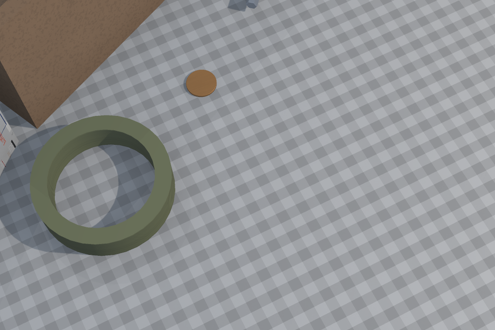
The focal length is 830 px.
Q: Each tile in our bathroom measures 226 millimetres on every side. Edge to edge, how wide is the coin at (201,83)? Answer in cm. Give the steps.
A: Depth ~ 64.2 cm
Edges: (186, 83), (216, 83)
Size in pixels = 216 - 186 = 30 px
True size = depth * size in pixels / focal length = 64.2 * 30 / 830 = 2.3 cm
